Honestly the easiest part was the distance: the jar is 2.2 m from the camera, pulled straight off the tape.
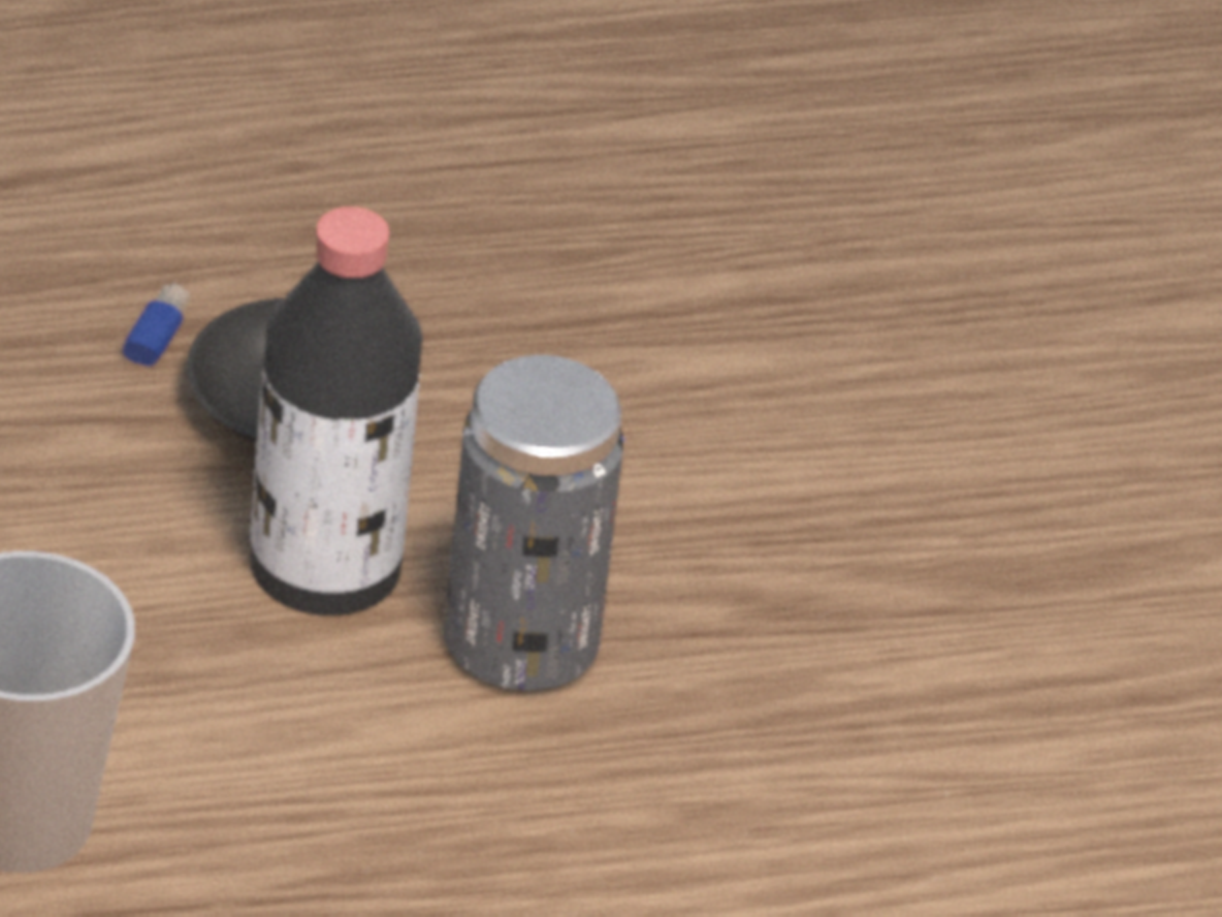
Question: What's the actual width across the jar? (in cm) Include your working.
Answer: Distance from the camera ~ 220.0 cm (given)
Edges: (454, 514), (612, 530)
Size in pixels = sqrt((612 - 454)**2 + (530 - 514)**2) = 159 px
Focal length ~ 6910 px
Physical size = distance from the camera * size in pixels / focal length = 220.0 * 159 / 6910 = 5.1 cm
